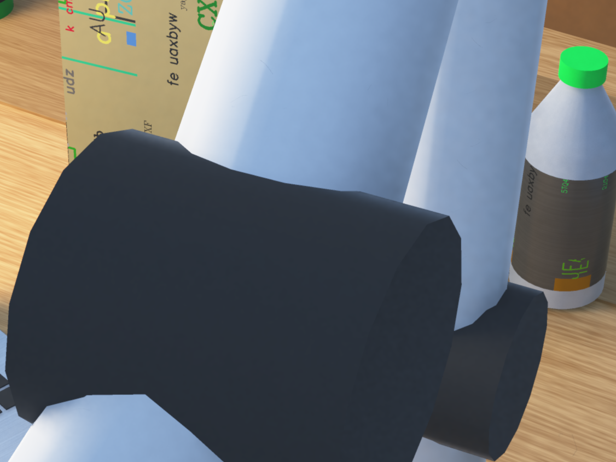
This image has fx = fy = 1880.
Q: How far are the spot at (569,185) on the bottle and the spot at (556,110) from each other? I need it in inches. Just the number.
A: 1.9
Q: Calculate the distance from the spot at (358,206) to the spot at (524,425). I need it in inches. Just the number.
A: 27.1
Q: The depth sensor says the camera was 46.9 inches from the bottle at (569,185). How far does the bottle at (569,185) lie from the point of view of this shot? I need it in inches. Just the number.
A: 46.9
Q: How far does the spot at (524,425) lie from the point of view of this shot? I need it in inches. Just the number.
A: 45.7
